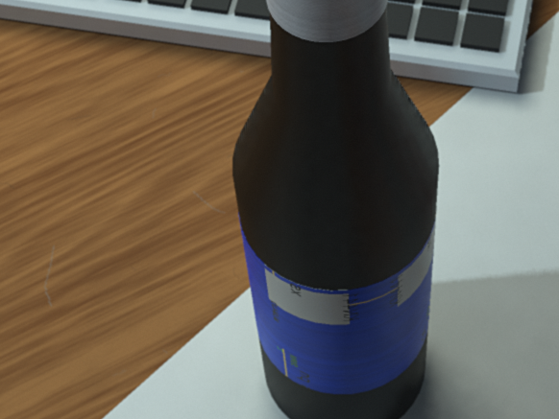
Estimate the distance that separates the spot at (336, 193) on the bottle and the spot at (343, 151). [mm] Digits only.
14
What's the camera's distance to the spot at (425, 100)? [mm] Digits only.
596
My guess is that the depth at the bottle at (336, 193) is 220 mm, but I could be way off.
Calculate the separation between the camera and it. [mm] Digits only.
390
